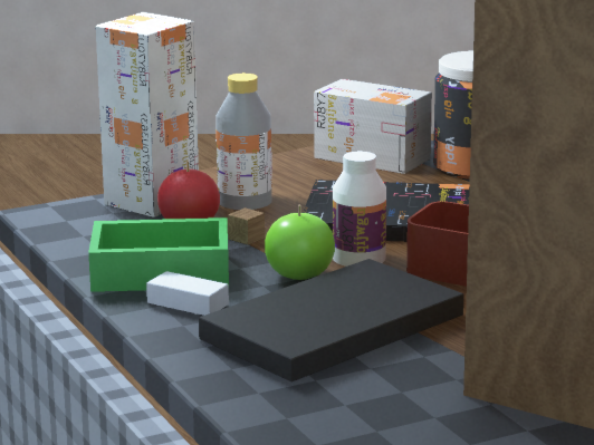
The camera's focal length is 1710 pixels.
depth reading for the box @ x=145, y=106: 5.6 feet
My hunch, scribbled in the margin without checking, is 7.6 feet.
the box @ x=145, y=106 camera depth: 5.6 feet
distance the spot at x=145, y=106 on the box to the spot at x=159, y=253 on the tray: 0.7 feet
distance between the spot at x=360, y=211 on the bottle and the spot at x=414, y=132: 1 foot
